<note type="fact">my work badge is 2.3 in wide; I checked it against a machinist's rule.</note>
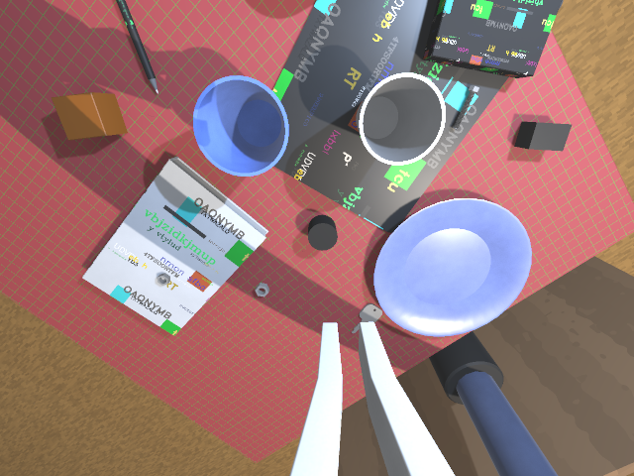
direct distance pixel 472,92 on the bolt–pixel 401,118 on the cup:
3.1 in
